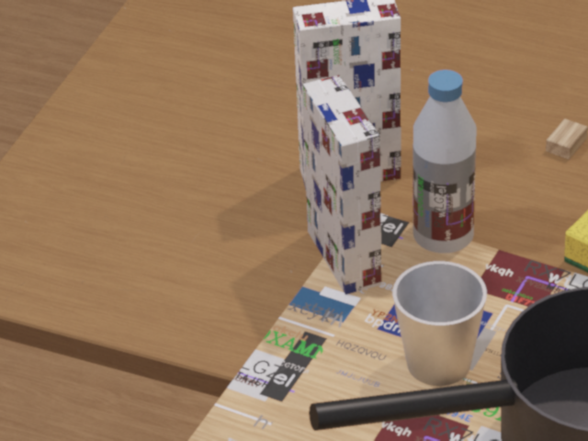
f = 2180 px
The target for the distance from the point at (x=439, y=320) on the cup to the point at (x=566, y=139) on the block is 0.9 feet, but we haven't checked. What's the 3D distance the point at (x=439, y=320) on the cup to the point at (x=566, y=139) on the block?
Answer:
1 foot
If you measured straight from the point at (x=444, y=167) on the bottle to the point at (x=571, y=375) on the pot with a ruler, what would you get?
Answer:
0.7 feet
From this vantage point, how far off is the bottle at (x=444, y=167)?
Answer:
6.4 feet
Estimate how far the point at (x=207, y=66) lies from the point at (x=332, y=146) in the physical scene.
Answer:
1.3 feet
